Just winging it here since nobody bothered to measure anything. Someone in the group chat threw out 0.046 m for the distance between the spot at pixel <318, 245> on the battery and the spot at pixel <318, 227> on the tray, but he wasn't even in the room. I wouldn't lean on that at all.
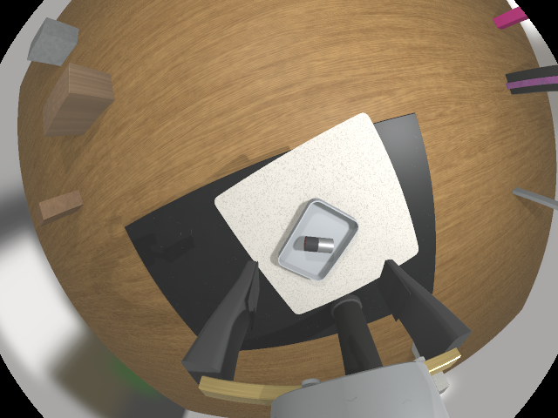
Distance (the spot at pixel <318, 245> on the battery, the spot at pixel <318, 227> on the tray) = 0.042 m
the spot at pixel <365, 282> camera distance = 0.463 m
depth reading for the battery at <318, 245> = 0.401 m
